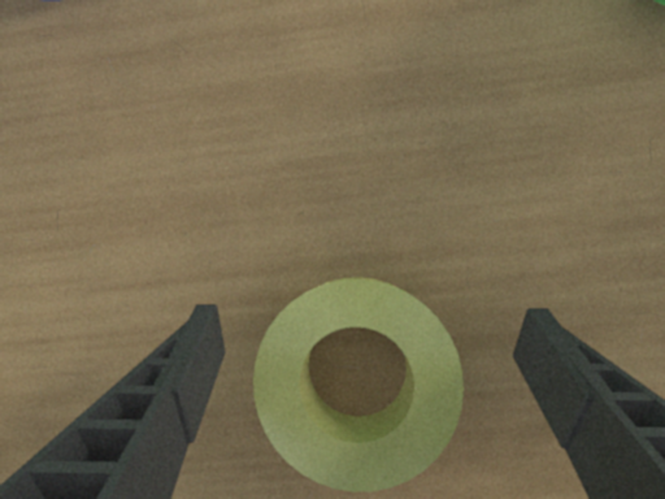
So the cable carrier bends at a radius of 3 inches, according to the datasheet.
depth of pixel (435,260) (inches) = 5
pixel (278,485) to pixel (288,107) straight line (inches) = 5
